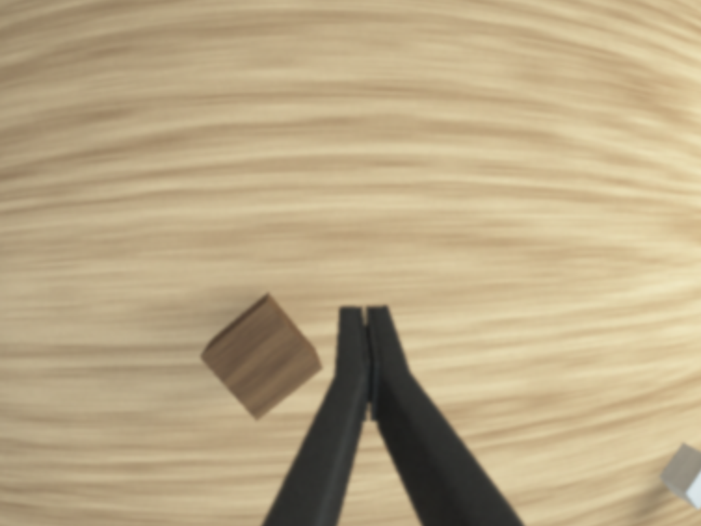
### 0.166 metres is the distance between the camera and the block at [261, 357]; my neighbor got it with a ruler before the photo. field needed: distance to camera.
It's 0.166 metres, as stated.

